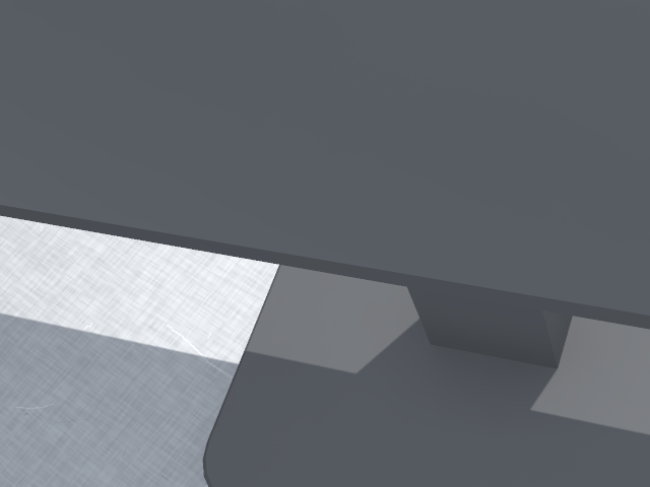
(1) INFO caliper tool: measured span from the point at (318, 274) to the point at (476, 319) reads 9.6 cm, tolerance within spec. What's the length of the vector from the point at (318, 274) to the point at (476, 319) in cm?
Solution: It's 9.6 centimeters, as stated.
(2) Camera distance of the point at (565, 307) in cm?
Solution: The depth is 48.2 centimeters.
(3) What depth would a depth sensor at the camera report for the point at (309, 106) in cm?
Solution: That's 42.3 centimeters.
